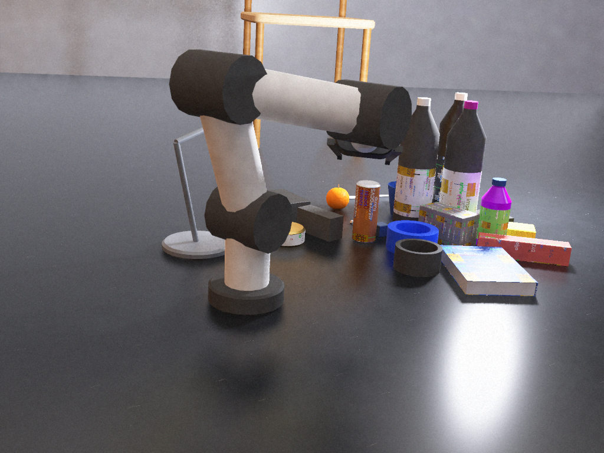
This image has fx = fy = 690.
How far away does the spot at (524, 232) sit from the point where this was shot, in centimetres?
161.2 centimeters

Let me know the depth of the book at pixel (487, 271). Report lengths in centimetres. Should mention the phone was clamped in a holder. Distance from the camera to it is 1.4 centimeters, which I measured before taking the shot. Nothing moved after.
That 1.4 centimeters doesn't fit this picture. I'd estimate 133.5 centimeters.

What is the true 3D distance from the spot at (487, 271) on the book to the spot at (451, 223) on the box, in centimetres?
21.9 centimeters

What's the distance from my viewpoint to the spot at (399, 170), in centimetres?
161.4 centimeters

